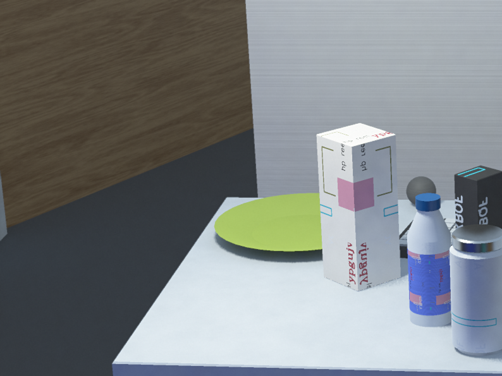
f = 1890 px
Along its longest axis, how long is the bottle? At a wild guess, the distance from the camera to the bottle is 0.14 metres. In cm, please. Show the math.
Distance from the camera ≈ 226.0 cm
Endpoints: (429, 193), (429, 327)
Apparent size = 327 − 193 = 134 px
Physical size = distance from the camera × apparent size ÷ focal length = 226.0 × 134 ÷ 1890 = 16.0 cm
